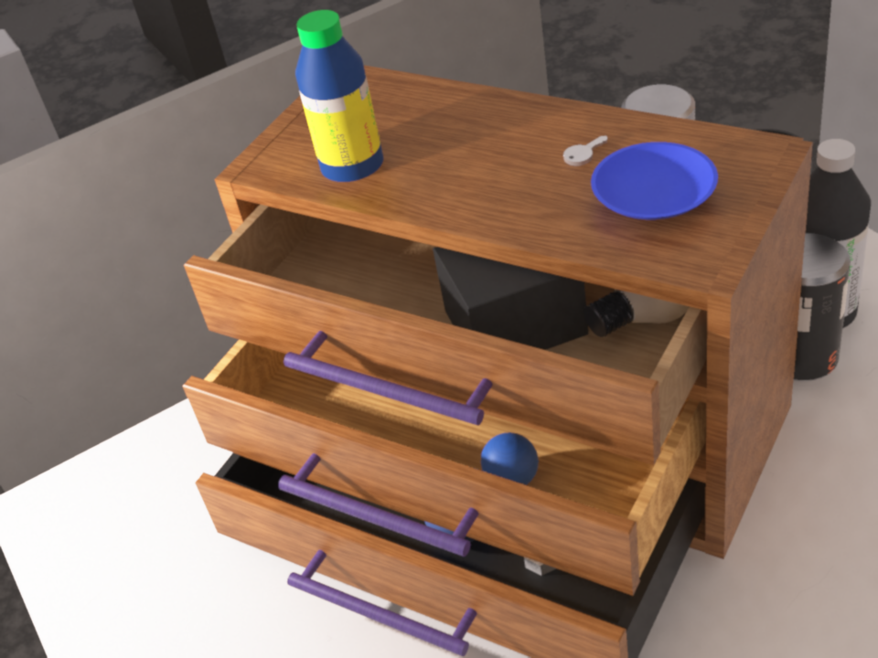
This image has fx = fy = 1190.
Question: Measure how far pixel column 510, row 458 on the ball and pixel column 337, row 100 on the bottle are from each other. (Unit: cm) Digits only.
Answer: 28.6

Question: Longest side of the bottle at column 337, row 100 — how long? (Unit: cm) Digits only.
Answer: 12.8

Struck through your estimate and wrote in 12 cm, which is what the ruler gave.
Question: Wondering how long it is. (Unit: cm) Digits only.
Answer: 12

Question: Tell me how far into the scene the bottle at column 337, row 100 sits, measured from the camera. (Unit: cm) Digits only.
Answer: 79.7

